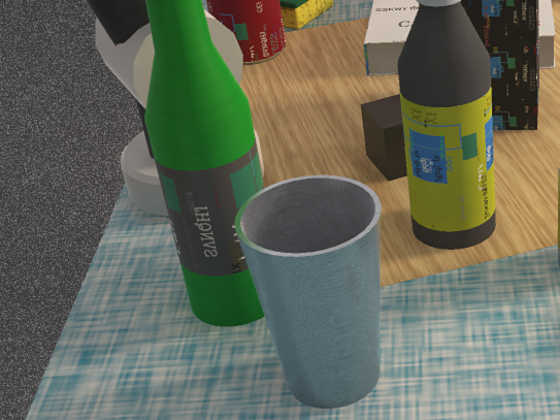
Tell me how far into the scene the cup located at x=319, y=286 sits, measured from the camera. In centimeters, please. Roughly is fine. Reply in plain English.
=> Depth: 54 cm.
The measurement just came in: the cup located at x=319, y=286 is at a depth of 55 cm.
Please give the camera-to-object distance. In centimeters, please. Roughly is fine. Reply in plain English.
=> The depth is 55 cm.
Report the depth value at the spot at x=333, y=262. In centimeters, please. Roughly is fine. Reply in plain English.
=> Depth: 54 cm.
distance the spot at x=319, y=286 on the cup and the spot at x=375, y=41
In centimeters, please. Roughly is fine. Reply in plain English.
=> 45 cm
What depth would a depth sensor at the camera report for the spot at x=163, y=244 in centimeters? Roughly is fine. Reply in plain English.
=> The depth is 78 cm.
